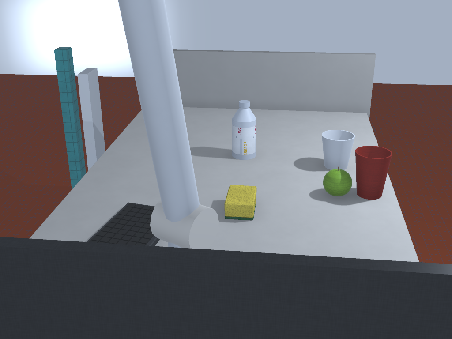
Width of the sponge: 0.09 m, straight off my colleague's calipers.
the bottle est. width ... 0.09 m
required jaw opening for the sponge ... 0.09 m
